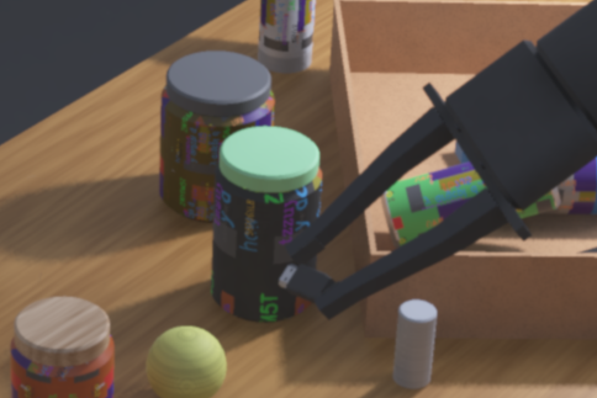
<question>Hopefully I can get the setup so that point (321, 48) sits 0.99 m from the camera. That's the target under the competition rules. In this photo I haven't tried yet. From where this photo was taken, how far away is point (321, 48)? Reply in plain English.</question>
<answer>The camera is separated from point (321, 48) by 2.12 m.</answer>
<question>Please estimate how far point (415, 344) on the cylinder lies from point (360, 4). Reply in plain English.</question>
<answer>The Euclidean distance from point (415, 344) on the cylinder to point (360, 4) measures 0.46 m.</answer>
